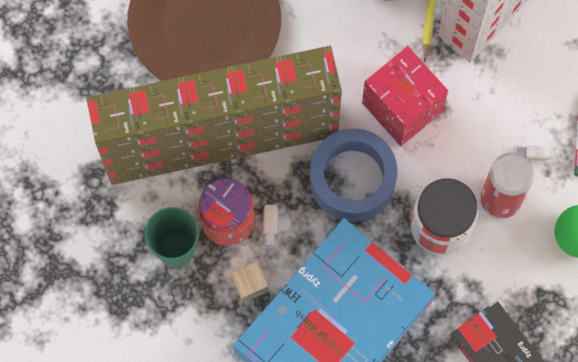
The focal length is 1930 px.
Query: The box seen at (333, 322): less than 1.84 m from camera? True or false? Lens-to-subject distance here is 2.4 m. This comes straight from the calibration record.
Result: False
